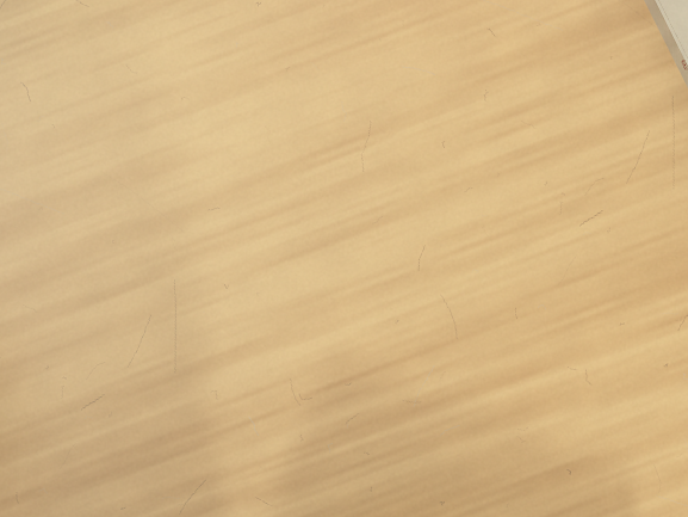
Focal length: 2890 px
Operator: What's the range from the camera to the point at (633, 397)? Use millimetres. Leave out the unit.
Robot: 944
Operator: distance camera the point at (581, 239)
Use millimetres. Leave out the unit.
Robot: 943
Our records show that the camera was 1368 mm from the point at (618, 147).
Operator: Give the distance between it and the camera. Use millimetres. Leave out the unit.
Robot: 1368
